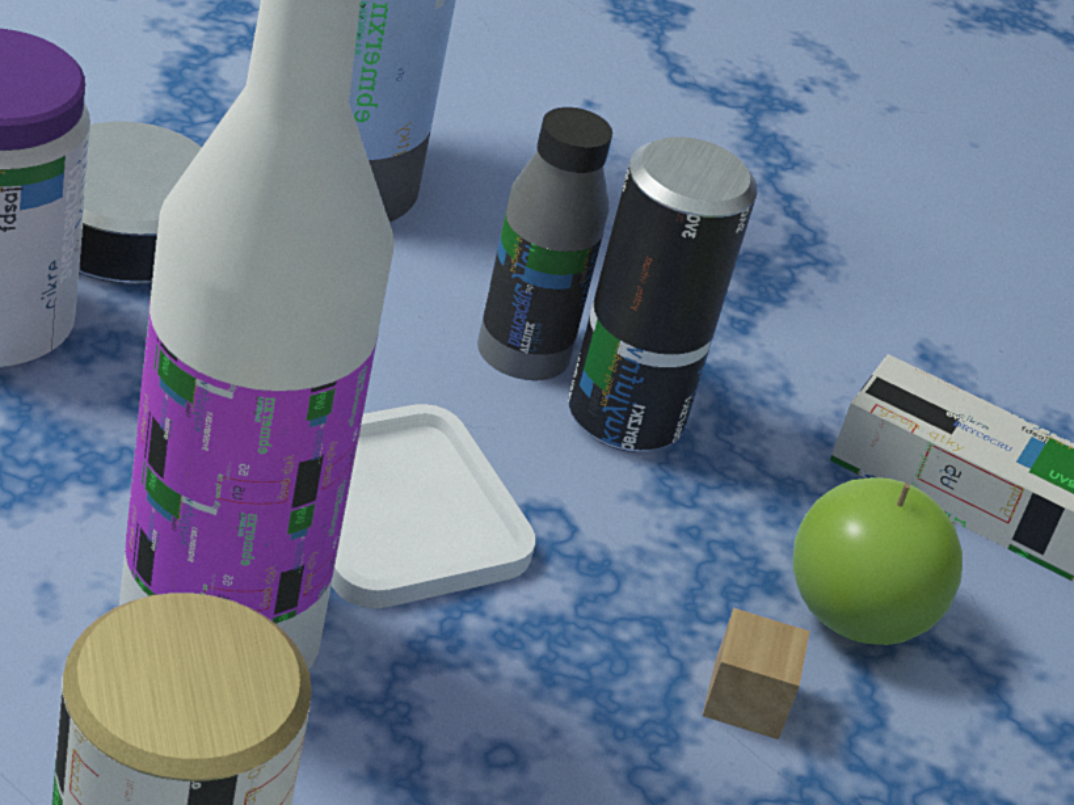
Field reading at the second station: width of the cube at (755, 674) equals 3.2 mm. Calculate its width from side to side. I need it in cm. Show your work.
3.2 mm can't be right, so I'll go by the picture.
Distance from the camera ≈ 81.1 cm
Opposite edges: (715, 661), (798, 686)
Size in the image = √((798 − 715)² + (686 − 661)²) = 87 px
Focal length ≈ 2190 px
Actual size = distance from the camera × size in the image / focal length = 81.1 × 87 / 2190 = 3.2 cm
